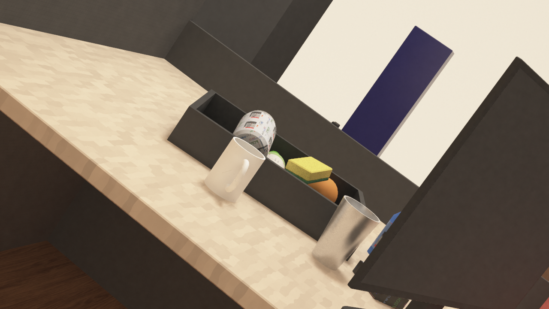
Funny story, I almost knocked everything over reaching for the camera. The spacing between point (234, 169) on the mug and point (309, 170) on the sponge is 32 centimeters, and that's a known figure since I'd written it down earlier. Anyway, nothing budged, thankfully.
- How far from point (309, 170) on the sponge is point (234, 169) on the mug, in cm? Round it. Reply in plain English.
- Based on your figure, 32 centimeters.
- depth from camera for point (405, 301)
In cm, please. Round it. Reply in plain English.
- It's 173 centimeters away.
